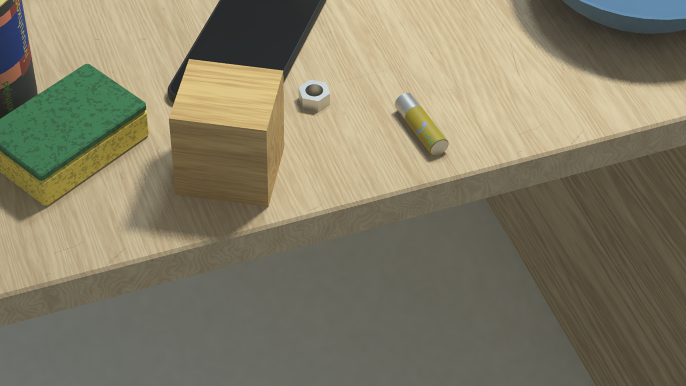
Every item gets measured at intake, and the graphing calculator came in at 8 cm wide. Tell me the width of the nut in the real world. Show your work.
Distance from the camera ≈ 105.6 cm
Opposite edges: (298, 95), (330, 95)
Apparent size = 330 - 298 = 32 px
Focal length ≈ 1560 px
True size = distance from the camera · apparent size / focal length = 105.6 · 32 / 1560 = 2.2 cm
